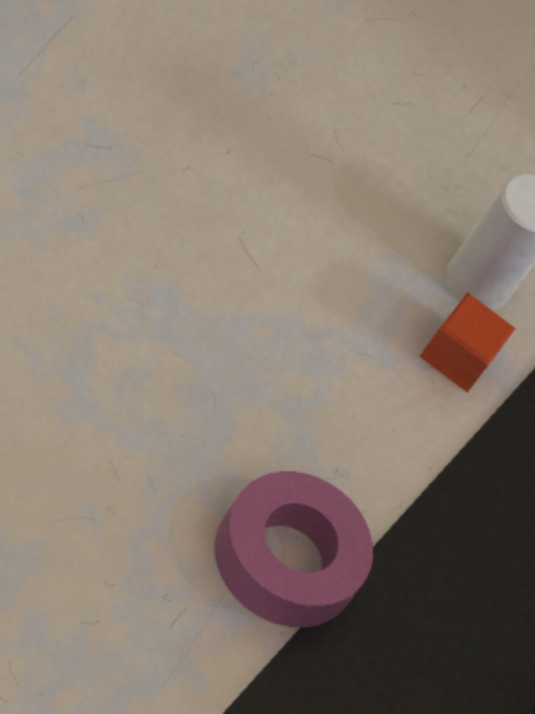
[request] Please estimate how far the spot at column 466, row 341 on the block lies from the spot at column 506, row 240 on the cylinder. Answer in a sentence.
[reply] Measured in 3D, the distance from the spot at column 466, row 341 on the block to the spot at column 506, row 240 on the cylinder is 0.05 meters.
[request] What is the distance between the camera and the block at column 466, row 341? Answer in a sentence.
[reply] Along the camera's viewing axis, the block at column 466, row 341 is 1.66 meters out.
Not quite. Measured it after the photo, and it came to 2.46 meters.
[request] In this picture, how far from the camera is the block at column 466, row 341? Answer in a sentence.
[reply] Relative to the camera, the block at column 466, row 341 sits at a depth of 2.46 meters.
